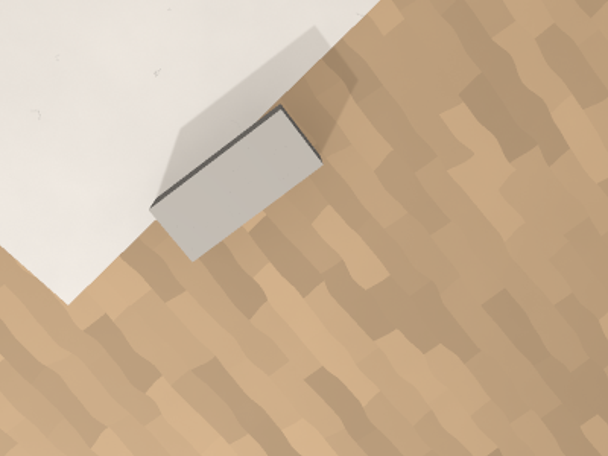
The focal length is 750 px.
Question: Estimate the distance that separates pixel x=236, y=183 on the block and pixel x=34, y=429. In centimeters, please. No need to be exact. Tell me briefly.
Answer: Approximately 17 cm.

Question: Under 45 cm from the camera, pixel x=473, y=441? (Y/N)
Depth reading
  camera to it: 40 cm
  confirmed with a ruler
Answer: Y

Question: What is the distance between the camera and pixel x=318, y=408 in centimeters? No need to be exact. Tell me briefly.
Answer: 39 cm.

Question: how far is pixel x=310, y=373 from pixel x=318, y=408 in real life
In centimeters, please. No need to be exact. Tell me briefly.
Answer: I get 2 cm.

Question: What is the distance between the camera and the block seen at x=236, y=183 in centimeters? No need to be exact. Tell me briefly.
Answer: The depth is 33 cm.

